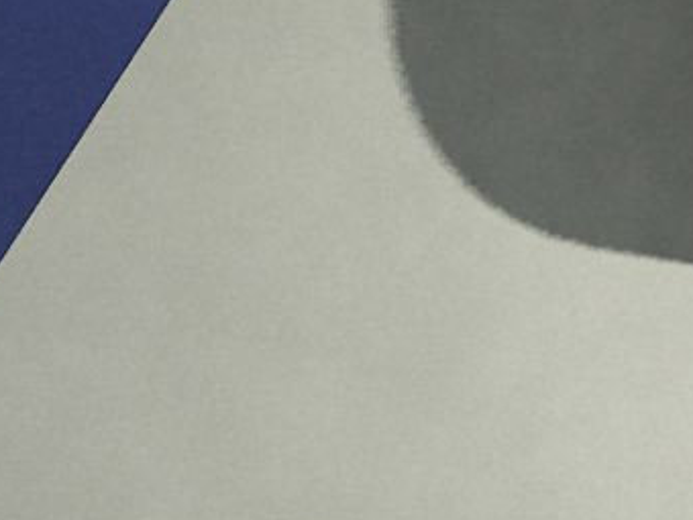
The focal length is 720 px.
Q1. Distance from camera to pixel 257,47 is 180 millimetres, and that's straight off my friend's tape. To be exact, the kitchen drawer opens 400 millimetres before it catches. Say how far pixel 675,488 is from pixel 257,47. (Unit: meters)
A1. approximately 0.171 m

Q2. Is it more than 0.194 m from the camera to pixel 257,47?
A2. no

